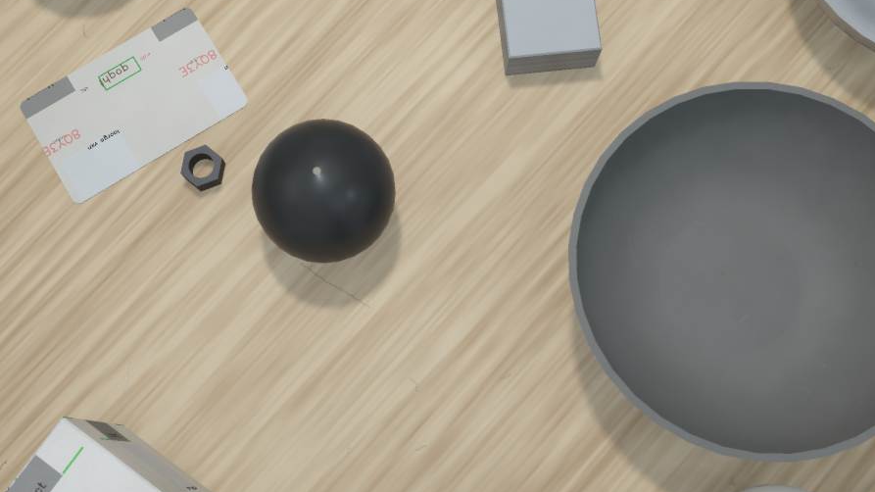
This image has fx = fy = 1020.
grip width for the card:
5.4cm.
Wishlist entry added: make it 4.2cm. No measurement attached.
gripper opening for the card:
5.4cm.
